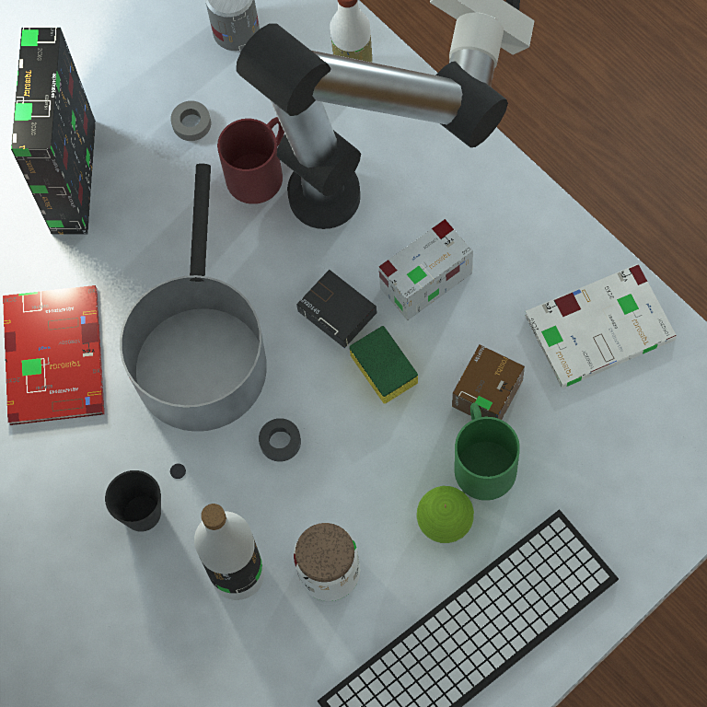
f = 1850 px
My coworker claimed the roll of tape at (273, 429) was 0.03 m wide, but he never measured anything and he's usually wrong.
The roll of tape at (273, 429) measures 0.06 m across.
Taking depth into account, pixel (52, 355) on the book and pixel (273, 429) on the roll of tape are 0.35 m apart.
